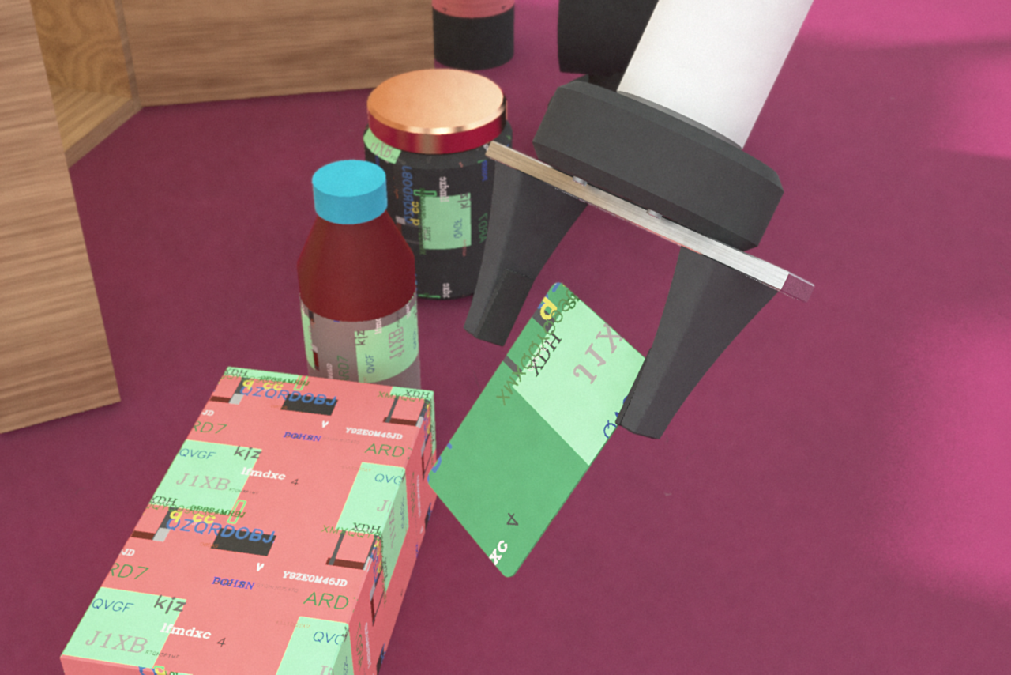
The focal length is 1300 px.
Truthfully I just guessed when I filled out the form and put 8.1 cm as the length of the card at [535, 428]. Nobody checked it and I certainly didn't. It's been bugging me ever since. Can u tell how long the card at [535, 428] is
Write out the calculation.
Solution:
Distance from the camera ≈ 43.0 cm
Edges: (469, 532), (606, 323)
Apparent size = √((606 − 469)² + (532 − 323)²) = 250 px
Physical size = distance from the camera × apparent size / focal length = 43.0 × 250 / 1300 = 8.3 cm
